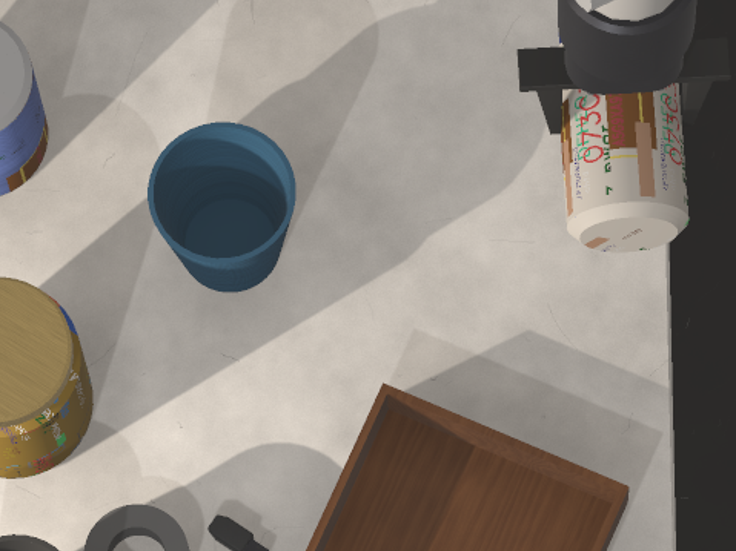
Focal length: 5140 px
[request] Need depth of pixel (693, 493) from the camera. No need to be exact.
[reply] 353 cm.
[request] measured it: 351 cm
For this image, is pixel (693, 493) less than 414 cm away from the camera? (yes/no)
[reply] Yes.
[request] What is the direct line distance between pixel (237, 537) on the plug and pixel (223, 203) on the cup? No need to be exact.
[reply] 19 cm.
